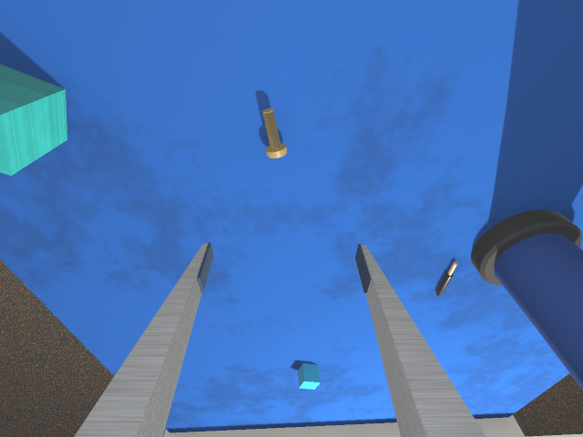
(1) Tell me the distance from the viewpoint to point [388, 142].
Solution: That's 21 centimeters.
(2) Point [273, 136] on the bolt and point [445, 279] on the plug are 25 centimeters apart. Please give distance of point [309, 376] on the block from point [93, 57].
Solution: I get 44.7 centimeters.
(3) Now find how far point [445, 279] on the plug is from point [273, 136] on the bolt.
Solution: I get 25 centimeters.
